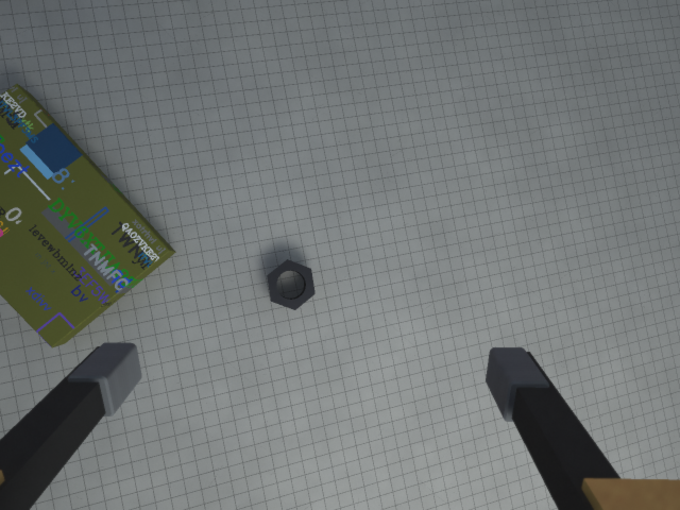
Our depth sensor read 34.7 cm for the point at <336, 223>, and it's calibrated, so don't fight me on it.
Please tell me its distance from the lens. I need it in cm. 34.7 cm
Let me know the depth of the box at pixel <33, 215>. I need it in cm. about 29.3 cm
